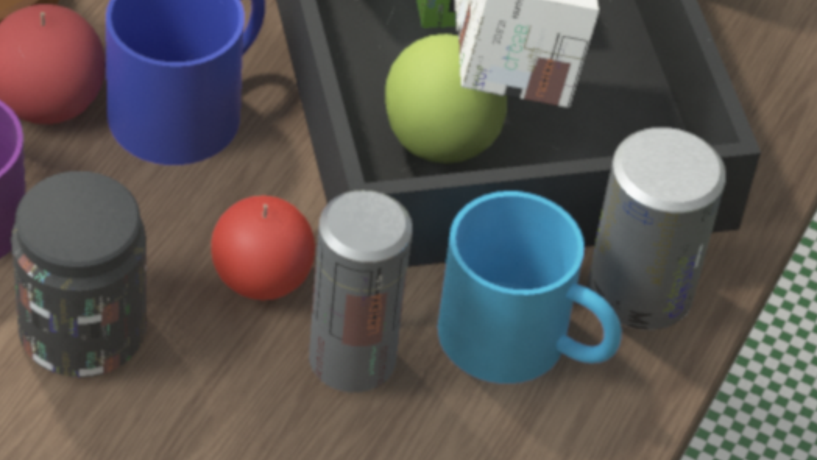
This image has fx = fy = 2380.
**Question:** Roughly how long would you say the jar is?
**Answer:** approximately 0.13 m

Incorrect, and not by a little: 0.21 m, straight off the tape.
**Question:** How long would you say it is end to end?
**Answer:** 0.21 m

